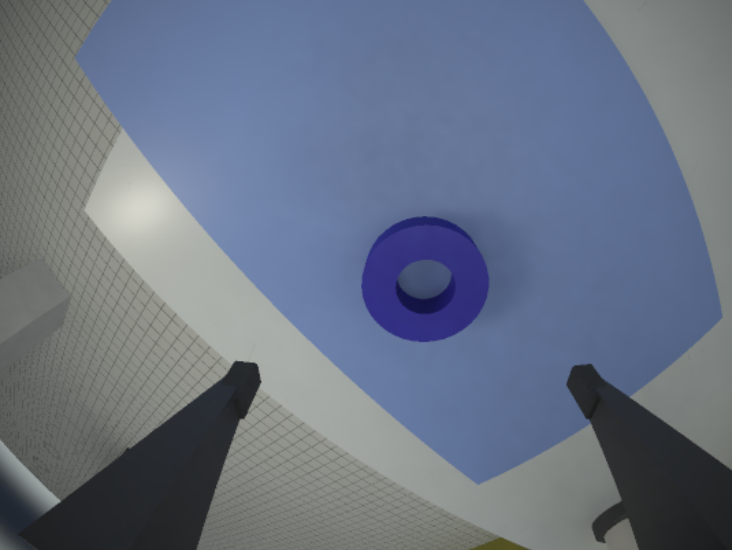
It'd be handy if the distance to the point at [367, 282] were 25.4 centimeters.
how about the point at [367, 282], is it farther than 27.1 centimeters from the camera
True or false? False
